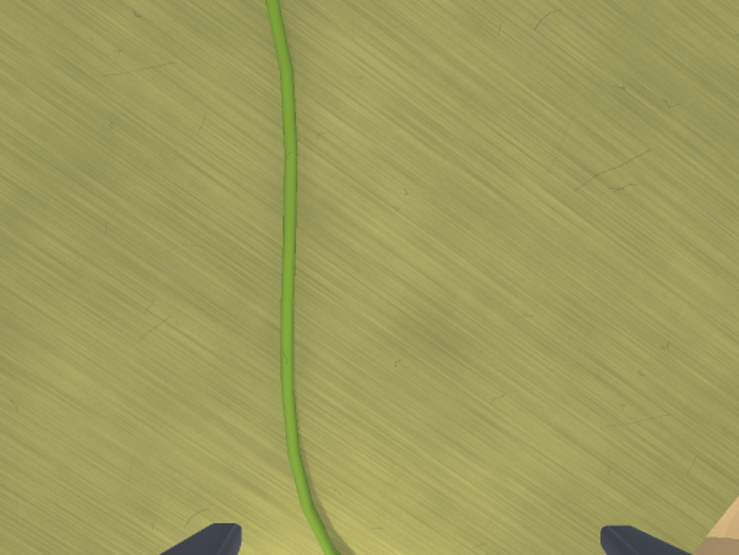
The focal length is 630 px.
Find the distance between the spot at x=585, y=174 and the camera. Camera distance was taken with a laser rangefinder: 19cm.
19cm.
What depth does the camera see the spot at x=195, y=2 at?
Approximately 18.2cm.
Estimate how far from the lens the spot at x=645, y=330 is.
Approximately 19.6cm.
